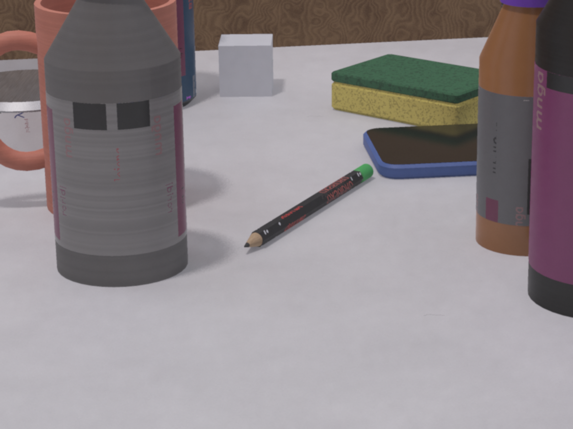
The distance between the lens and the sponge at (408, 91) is 100.8 centimetres.
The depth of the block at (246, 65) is 107.8 centimetres.
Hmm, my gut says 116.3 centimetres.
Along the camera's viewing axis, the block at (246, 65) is 107.8 centimetres out.
